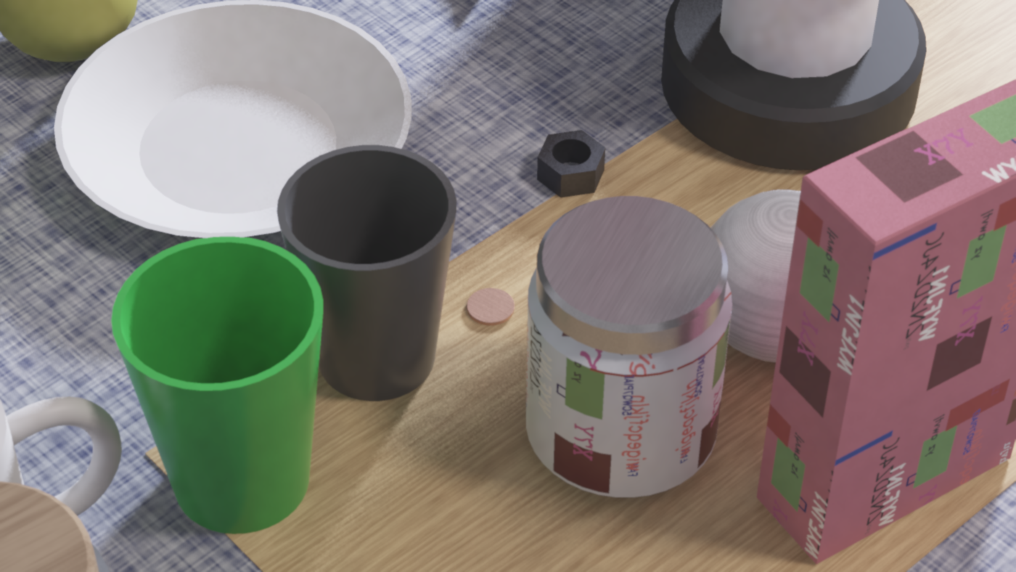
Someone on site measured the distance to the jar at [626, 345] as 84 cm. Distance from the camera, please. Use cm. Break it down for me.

Distance from the camera = 84.0 cm, as given
Answer: 84.0 cm
